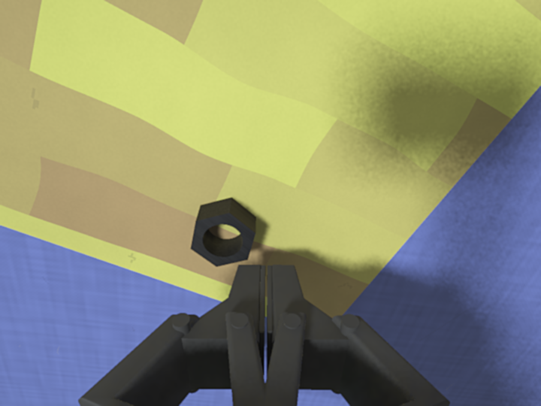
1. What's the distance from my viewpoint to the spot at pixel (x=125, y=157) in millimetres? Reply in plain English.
110 millimeters, roughly.
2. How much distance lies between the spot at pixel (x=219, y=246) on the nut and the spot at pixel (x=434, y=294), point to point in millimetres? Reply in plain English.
It's about 89 millimeters.
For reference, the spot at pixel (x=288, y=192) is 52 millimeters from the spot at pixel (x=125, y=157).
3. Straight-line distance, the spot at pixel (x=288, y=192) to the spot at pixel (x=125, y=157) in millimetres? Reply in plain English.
52 millimeters
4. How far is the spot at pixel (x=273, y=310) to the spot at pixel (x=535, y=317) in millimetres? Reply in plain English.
123 millimeters
